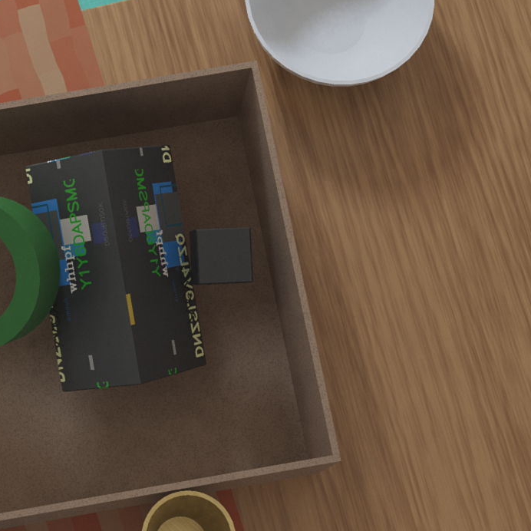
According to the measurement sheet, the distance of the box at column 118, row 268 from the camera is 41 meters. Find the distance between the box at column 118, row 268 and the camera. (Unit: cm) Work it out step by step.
41 meters can't be right, so I'll go by the picture.
Real size ~ 16.8 cm
Edges: (96, 151), (135, 384)
Size in pixels = sqrt((135 - 96)**2 + (384 - 151)**2) = 236 px
Focal length ~ 1490 px
Depth = focal length * real size / size in pixels = 1490 * 16.8 / 236 = 106.1 cm
